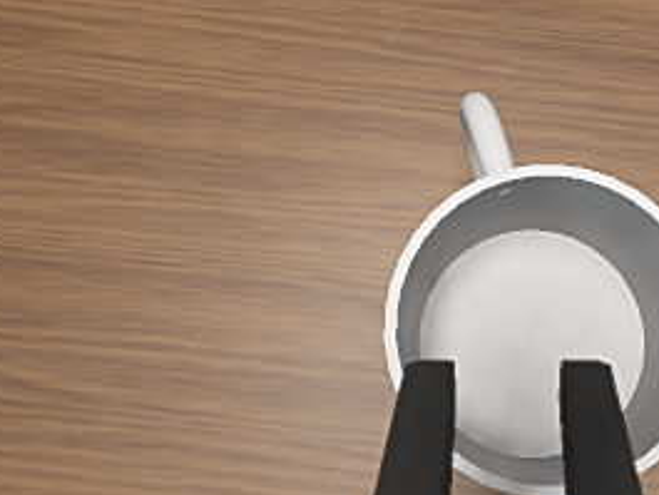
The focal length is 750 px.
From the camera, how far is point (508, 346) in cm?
27 centimeters

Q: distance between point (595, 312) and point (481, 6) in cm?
13.4 centimeters

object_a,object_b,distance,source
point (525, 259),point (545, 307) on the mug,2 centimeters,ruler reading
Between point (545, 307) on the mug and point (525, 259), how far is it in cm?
2 centimeters

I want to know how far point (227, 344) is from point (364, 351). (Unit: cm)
5.3 centimeters

